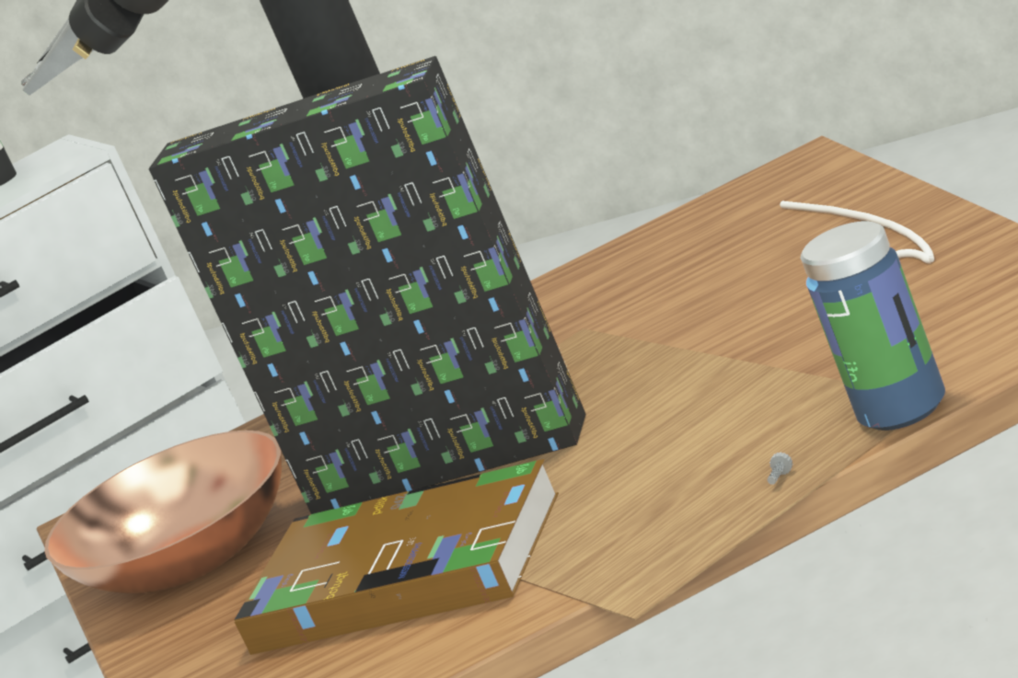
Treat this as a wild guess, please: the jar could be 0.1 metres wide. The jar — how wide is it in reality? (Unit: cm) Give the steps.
Depth ≈ 171.6 cm
Endpoints: (828, 342), (917, 310)
Apparent size = √((917 − 828)² + (342 − 310)²) = 95 px
Focal length ≈ 2720 px
Physical size = depth × apparent size / focal length = 171.6 × 95 / 2720 = 6.0 cm
